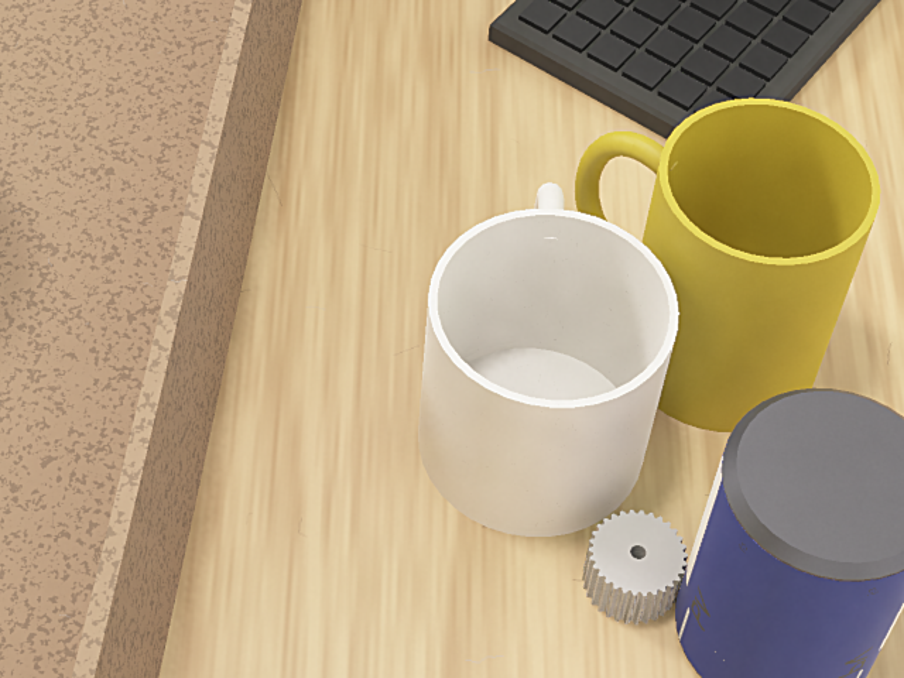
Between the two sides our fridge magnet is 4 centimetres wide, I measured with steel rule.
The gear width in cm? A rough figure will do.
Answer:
4 centimetres.
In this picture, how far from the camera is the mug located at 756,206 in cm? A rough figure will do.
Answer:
77 centimetres.
